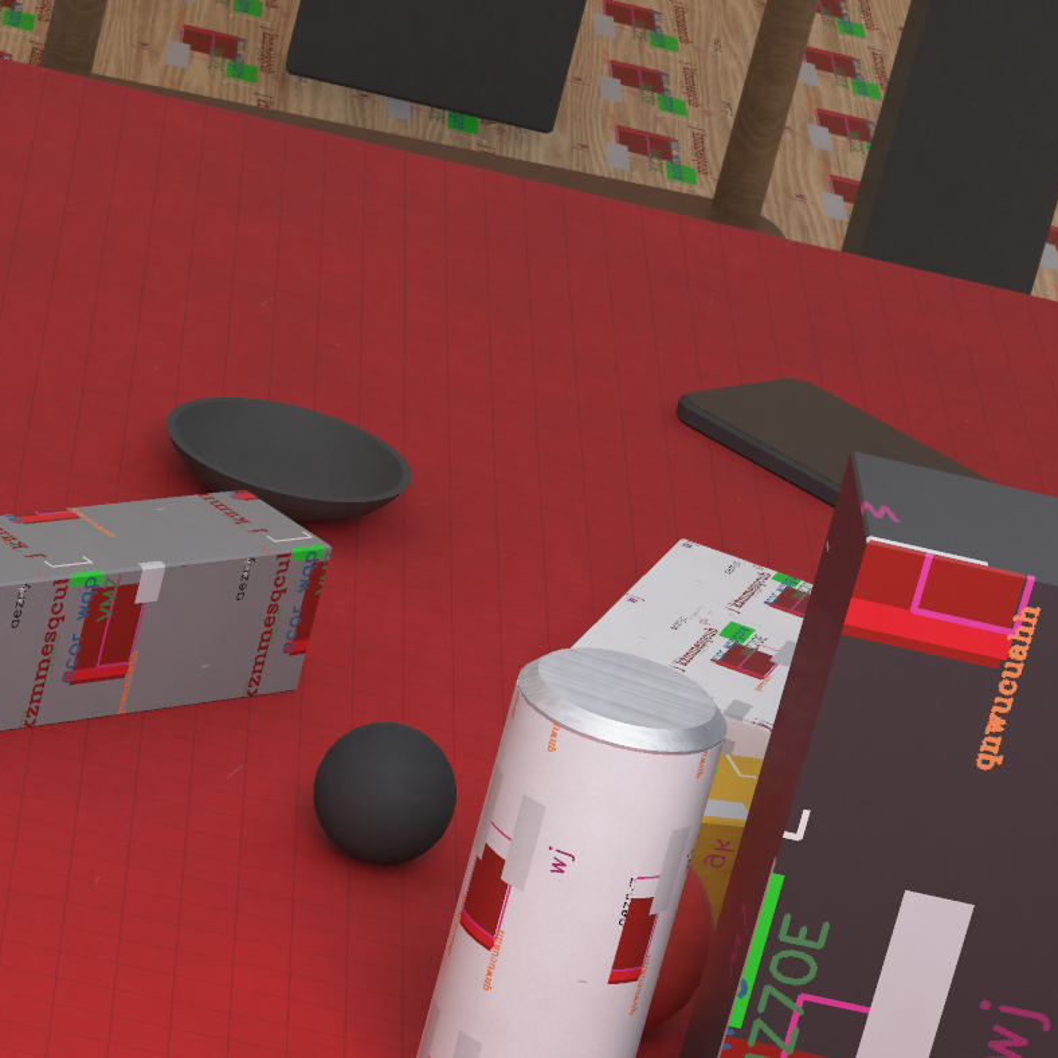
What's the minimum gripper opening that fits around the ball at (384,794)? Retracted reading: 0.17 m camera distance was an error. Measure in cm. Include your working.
Distance: about 164.0 cm
Edge pixels: (314, 794), (455, 794)
Size in the image = 455 - 314 = 141 px
Focal length: about 5960 px
Physical size = distance * size in the image / focal length = 164.0 * 141 / 5960 = 3.9 cm
